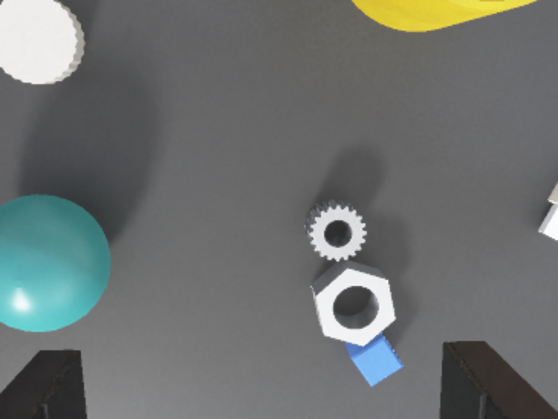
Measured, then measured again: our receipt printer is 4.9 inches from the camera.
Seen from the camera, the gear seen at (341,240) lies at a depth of 13 inches.
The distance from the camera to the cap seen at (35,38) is 11.5 inches.
